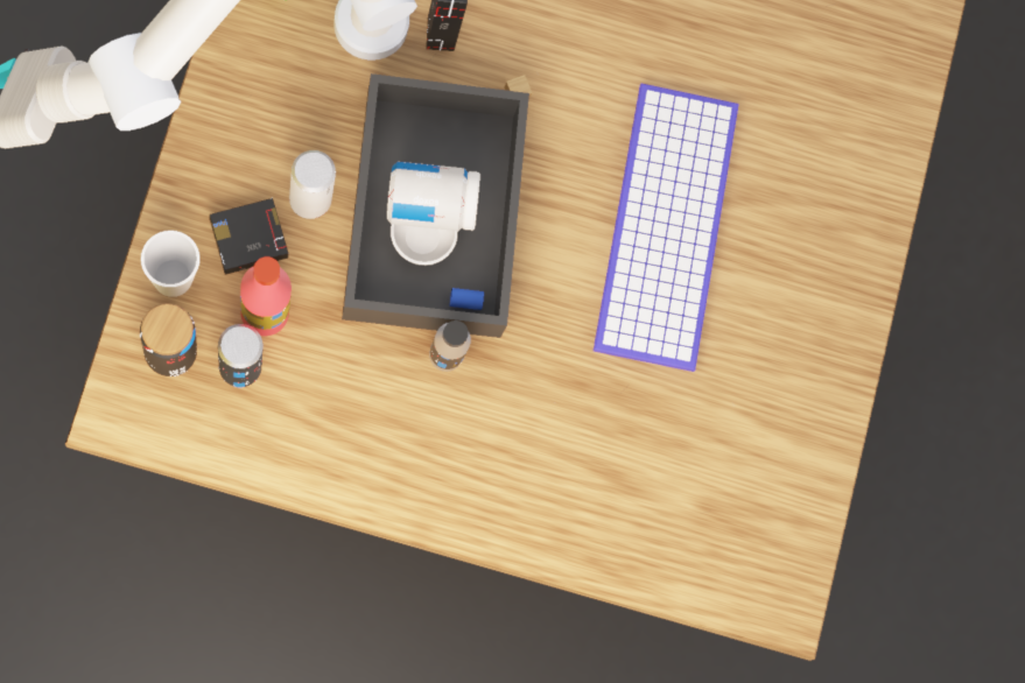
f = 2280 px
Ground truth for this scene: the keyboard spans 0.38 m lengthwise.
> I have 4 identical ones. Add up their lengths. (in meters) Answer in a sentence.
Going by the figure you gave, it's 1.52 m.
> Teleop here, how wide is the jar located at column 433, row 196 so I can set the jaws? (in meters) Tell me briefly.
0.11 m wide.
